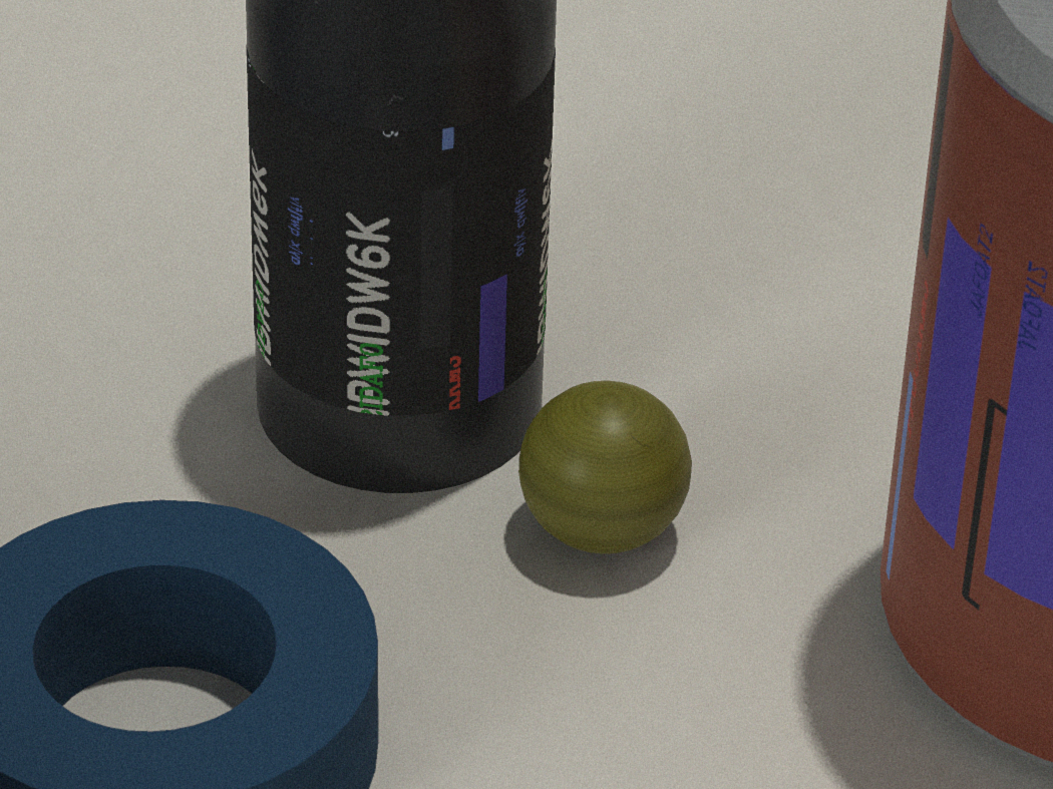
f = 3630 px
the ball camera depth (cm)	51.3
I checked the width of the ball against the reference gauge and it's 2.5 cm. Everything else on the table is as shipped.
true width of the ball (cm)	2.5
